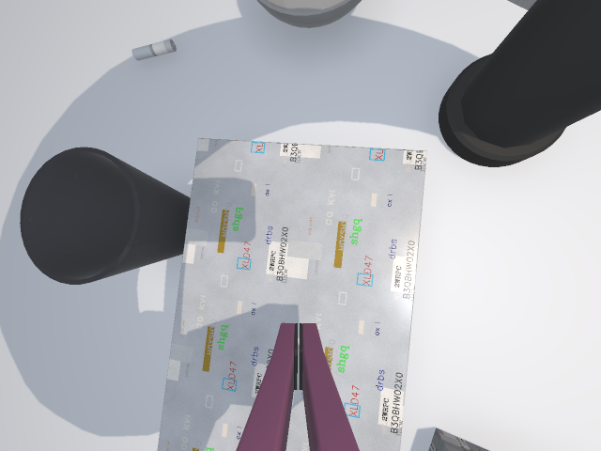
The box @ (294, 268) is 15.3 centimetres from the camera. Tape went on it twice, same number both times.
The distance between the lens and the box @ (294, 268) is 15.3 centimetres.
